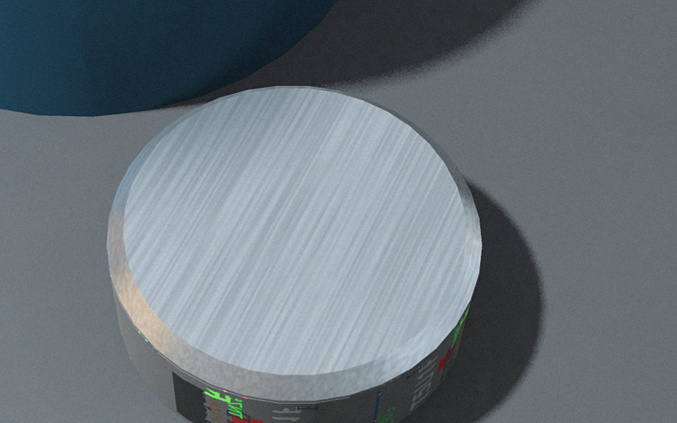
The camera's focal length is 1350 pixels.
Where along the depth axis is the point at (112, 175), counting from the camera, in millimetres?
about 349 mm
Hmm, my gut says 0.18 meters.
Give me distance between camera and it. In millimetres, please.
about 349 mm
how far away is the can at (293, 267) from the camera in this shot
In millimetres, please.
about 295 mm
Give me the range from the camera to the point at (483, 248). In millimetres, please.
about 342 mm
